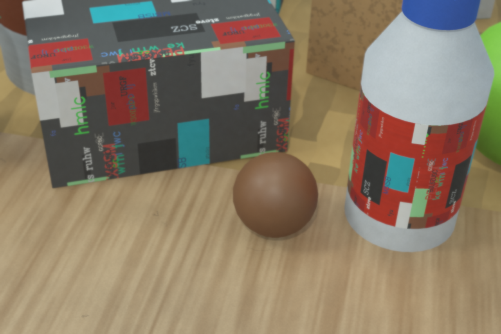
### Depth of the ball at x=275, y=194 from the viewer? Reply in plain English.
34.8 cm from the camera.

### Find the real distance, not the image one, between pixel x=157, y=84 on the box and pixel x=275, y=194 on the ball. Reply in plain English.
I'd say 8 cm.

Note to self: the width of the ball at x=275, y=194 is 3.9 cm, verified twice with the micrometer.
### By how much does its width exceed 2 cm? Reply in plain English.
That would be 1.9 cm.

